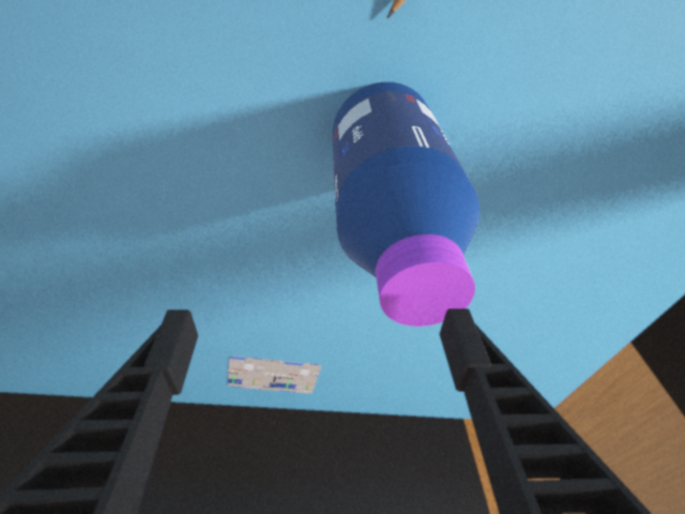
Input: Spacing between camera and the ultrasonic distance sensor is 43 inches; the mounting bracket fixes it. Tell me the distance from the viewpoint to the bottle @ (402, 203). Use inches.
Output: ~5 inches
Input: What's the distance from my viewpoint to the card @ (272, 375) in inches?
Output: ~14.6 inches
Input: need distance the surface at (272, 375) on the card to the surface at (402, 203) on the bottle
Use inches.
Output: ~11.5 inches
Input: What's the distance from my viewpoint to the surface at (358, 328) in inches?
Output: ~12.9 inches
